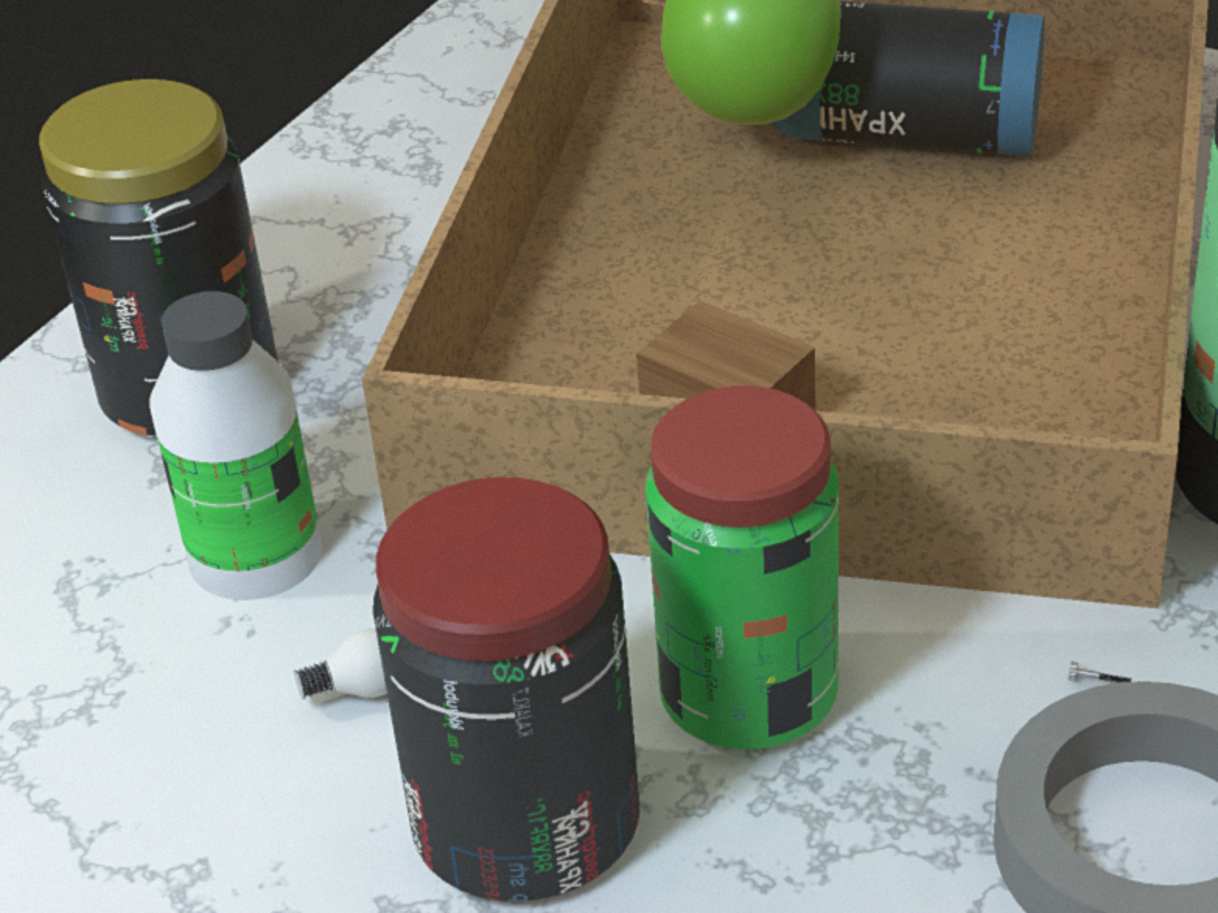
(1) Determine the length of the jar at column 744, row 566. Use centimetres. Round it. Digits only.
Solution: 13
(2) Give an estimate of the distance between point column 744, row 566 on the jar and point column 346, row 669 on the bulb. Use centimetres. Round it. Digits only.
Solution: 16
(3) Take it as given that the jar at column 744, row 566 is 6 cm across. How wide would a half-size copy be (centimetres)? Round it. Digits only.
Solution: 3
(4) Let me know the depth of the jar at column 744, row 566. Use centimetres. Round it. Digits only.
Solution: 75
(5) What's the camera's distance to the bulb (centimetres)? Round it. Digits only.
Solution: 82
